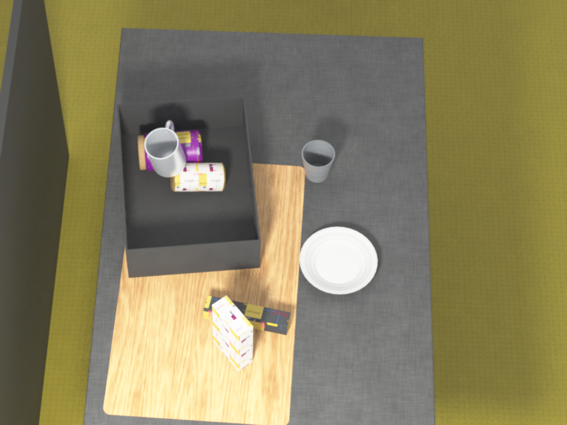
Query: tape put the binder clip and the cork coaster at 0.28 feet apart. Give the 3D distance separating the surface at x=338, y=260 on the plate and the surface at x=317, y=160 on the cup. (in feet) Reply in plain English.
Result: The surface at x=338, y=260 on the plate and the surface at x=317, y=160 on the cup are 0.9 feet apart.
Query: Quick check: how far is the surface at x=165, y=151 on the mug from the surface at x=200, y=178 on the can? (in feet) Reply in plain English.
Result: The segment joining the surface at x=165, y=151 on the mug and the surface at x=200, y=178 on the can has a length of 0.3 feet.
